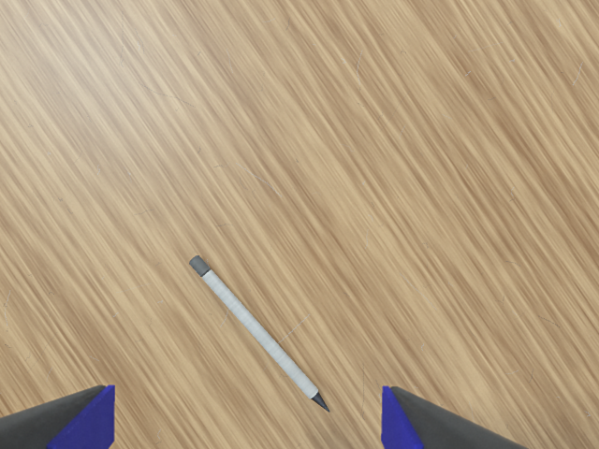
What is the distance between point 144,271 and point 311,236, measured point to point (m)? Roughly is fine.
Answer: about 0.1 metres
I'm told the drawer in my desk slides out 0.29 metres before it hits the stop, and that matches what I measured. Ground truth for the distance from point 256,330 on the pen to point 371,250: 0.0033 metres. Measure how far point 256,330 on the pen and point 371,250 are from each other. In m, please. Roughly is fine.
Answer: It looks closer to 0.08 metres, so I'd double-check that 0.0033 metres.
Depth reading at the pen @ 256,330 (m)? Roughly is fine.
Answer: about 0.25 metres
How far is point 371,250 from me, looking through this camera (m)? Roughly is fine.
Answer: about 0.26 metres
